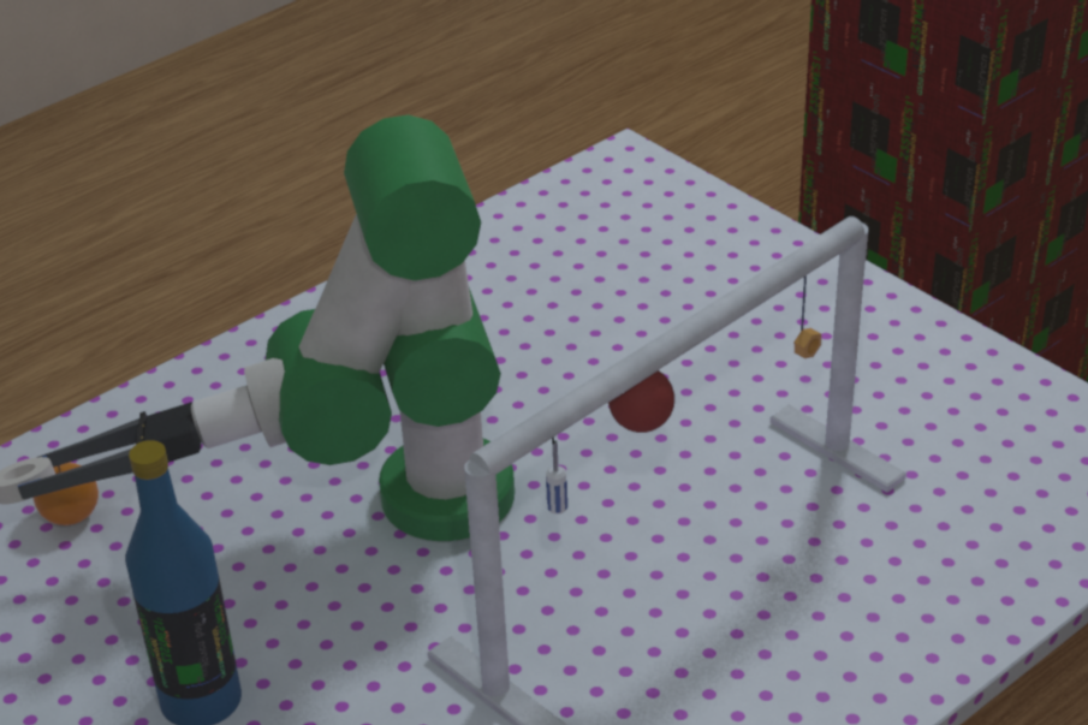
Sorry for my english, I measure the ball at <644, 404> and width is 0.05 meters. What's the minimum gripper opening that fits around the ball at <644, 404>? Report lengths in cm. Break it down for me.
Physical size = 5.0 cm (as stated)
There's nothing to calculate: the width is 5.0 cm.
